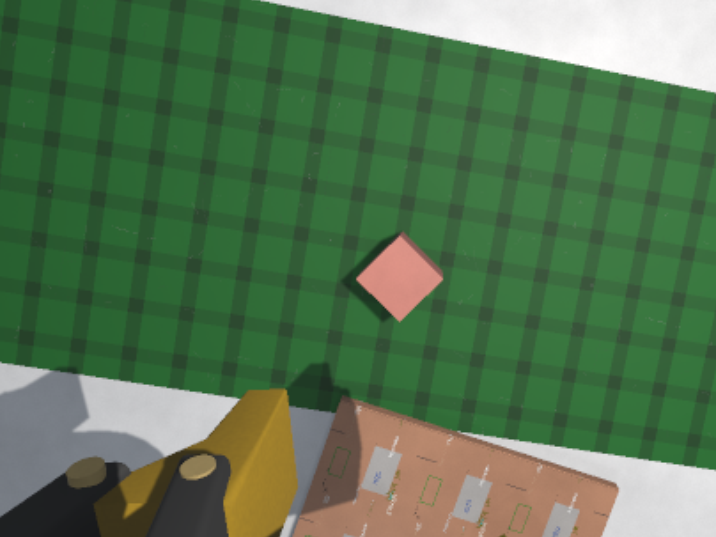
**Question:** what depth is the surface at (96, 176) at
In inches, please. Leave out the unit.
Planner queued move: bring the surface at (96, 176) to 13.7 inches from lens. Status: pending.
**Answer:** 18.2

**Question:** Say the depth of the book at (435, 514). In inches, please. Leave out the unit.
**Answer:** 17.9

